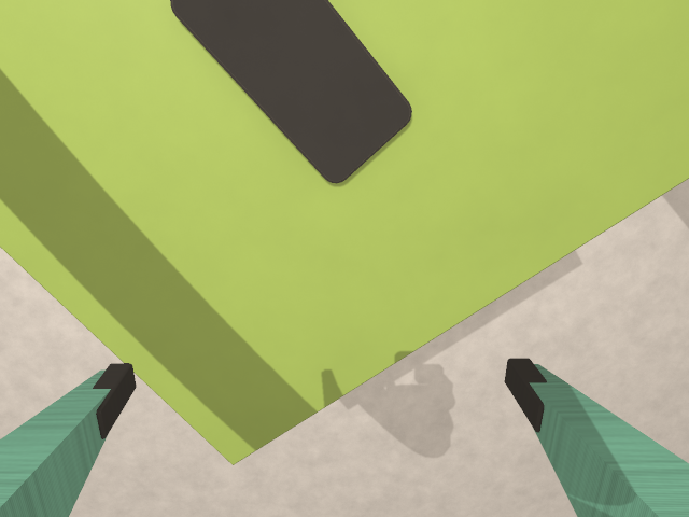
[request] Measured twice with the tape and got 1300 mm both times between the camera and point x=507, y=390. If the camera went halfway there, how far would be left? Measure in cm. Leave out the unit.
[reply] 65
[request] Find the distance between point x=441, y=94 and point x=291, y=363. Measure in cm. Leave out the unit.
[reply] 19.3
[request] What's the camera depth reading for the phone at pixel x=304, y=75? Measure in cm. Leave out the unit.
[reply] 24.8
